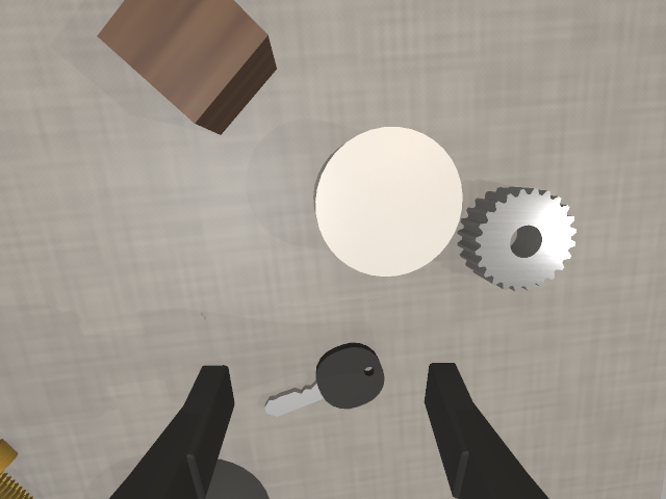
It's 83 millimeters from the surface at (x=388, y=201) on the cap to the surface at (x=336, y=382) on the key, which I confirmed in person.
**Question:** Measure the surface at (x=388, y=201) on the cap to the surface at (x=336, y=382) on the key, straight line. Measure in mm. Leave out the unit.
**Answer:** 83

